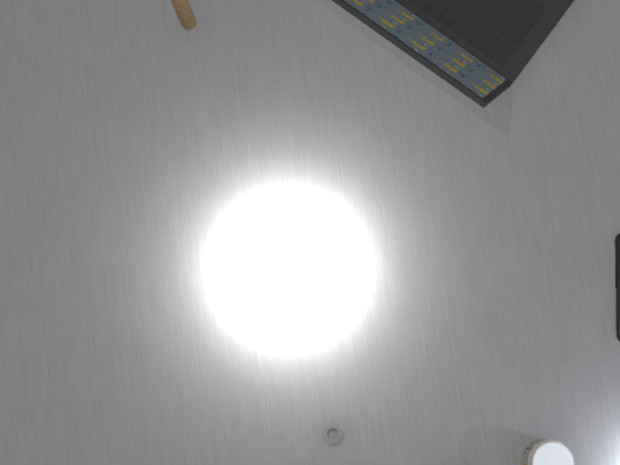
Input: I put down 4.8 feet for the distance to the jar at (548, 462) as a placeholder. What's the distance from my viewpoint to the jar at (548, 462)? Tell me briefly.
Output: I'd estimate 5.4 feet.
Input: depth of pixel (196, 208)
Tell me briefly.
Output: It's 5.9 feet away.
